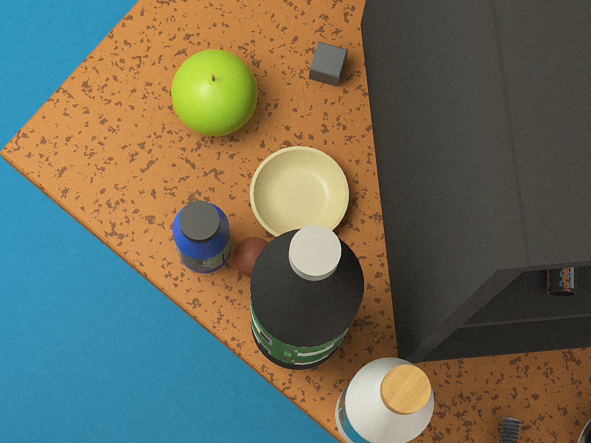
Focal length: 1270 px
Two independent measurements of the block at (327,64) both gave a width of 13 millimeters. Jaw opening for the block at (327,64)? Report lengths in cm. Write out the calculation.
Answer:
Physical size: about 1.3 cm (given)
So the width is 1.3 cm.
